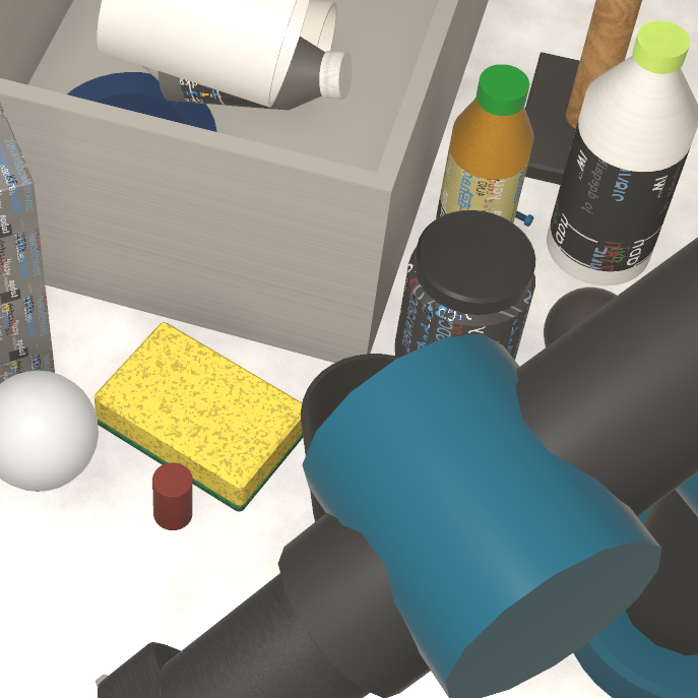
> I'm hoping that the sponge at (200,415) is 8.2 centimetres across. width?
7.4 centimetres.
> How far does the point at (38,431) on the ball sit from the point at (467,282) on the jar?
26 centimetres.
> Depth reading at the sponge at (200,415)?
100.5 centimetres.
